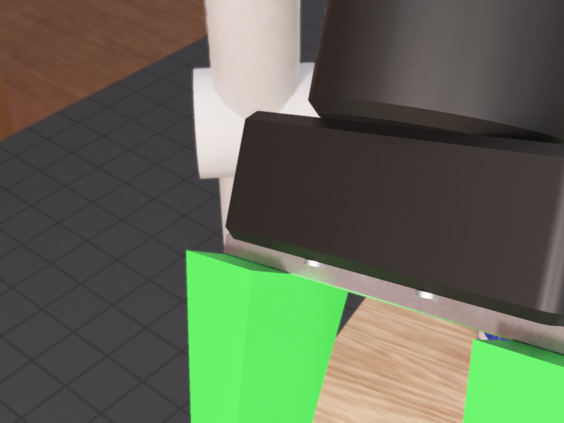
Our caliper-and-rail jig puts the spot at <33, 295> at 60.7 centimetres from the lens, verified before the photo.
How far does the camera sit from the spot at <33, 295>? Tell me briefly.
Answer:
Depth: 60.7 centimetres.
